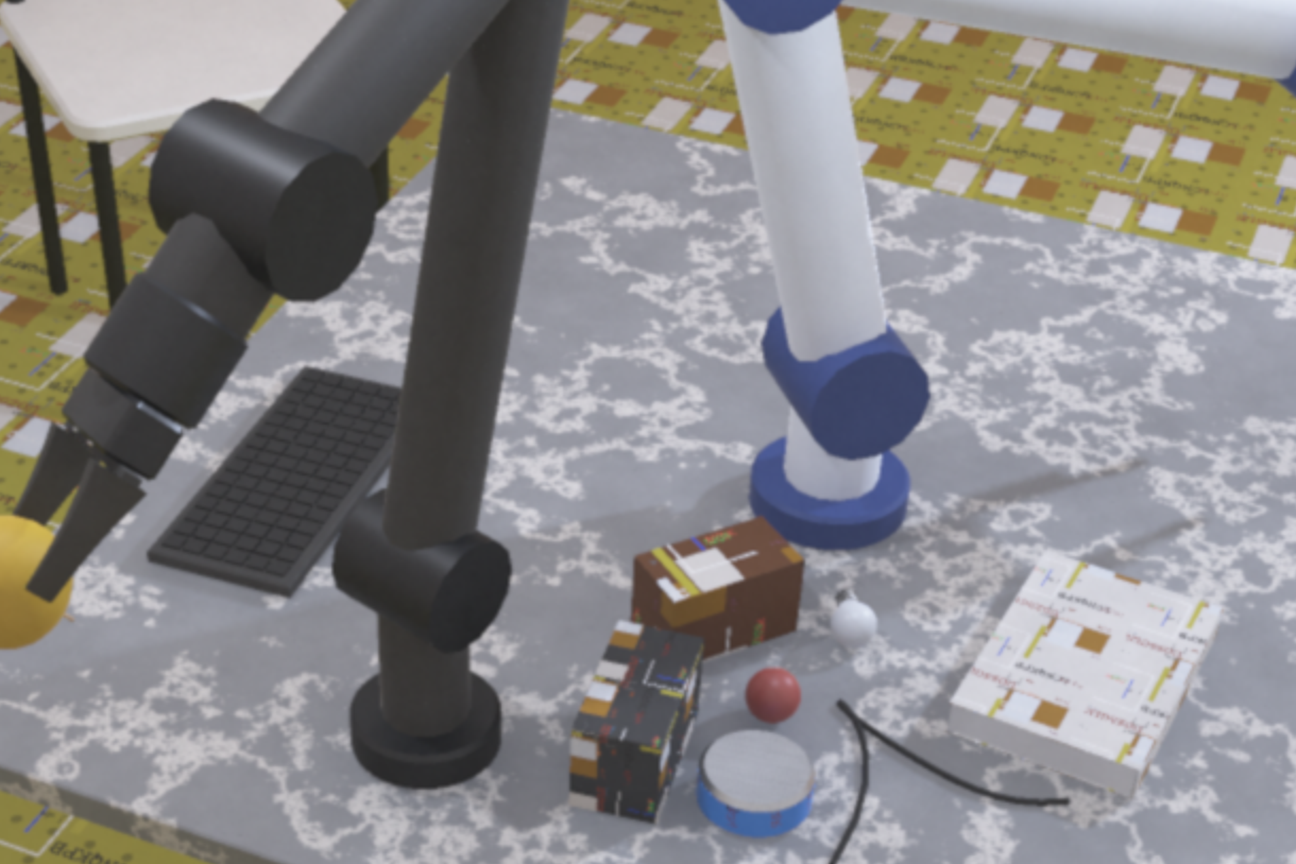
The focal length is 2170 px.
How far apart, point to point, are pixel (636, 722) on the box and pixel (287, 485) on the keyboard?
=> 1.5ft
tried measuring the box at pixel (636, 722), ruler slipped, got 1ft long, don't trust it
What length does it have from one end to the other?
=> 0.5ft
